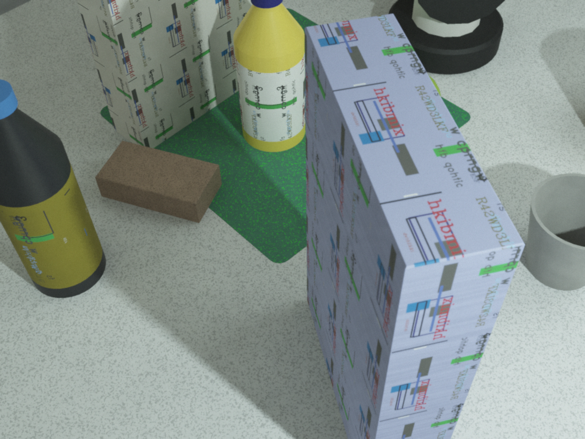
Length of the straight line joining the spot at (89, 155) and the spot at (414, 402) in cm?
48.2 centimeters
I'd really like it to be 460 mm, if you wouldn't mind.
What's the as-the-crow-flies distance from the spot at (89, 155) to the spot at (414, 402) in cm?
48.2 centimeters
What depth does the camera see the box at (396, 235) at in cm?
29.9 centimeters
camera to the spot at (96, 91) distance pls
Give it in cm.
80.9 centimeters
